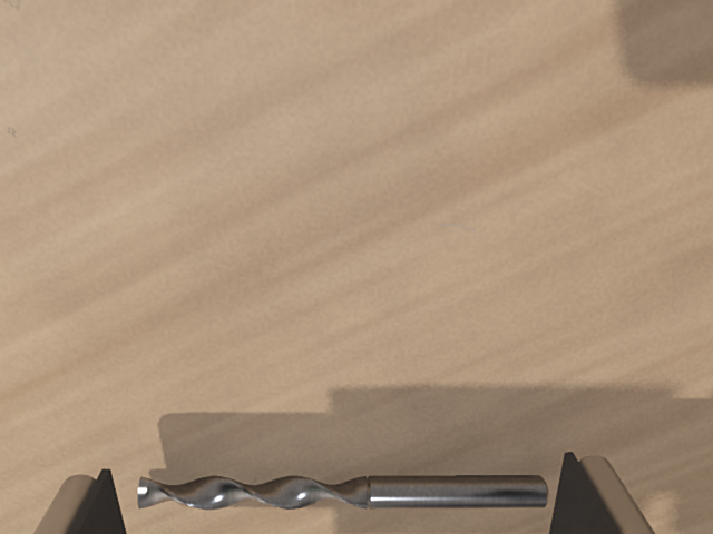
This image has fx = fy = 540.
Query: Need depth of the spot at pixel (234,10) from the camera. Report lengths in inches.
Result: 2.7 in.
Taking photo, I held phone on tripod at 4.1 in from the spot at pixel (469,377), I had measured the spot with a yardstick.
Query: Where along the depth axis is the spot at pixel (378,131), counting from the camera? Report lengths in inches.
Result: 3.3 in.
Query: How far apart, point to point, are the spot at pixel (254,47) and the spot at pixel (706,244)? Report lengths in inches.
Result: 3.3 in.
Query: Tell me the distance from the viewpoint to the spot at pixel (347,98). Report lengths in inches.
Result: 3.2 in.
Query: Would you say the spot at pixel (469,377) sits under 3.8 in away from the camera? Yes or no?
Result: No.
